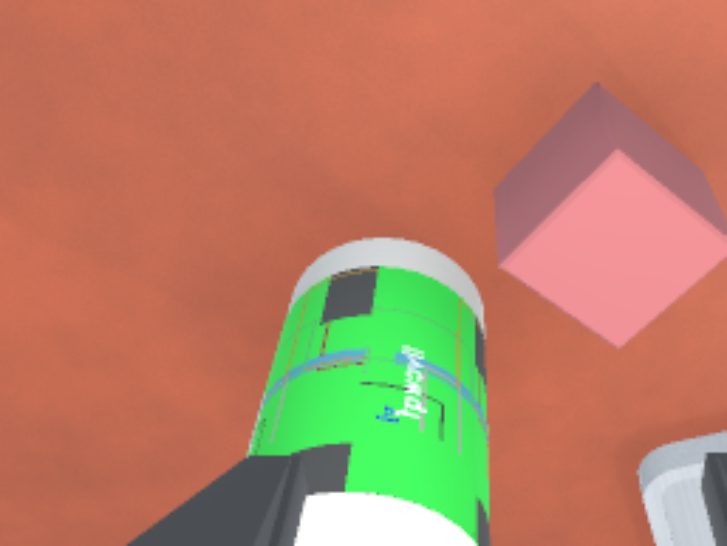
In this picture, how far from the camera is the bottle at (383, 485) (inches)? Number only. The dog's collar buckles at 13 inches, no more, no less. 7.2
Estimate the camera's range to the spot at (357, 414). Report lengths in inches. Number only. 7.8
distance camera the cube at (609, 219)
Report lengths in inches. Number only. 7.9
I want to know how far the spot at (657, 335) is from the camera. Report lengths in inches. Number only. 10.6
